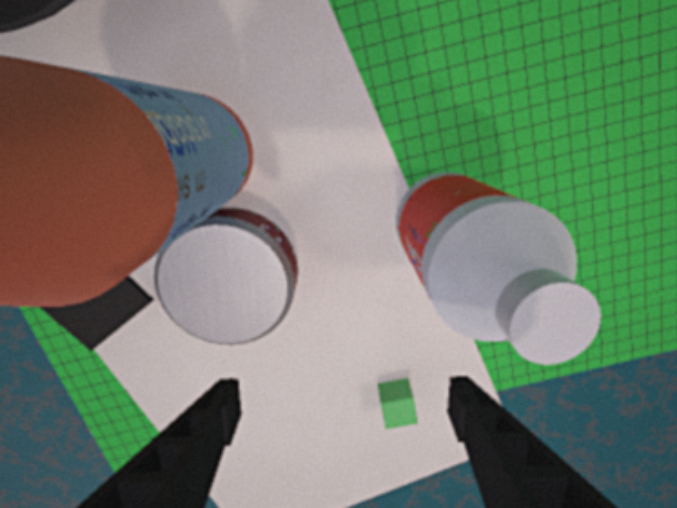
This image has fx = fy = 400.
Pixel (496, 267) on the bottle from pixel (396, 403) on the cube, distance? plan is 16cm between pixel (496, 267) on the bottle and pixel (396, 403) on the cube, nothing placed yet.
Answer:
17.3cm
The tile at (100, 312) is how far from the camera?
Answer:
28.5cm
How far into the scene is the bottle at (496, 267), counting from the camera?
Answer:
14.8cm
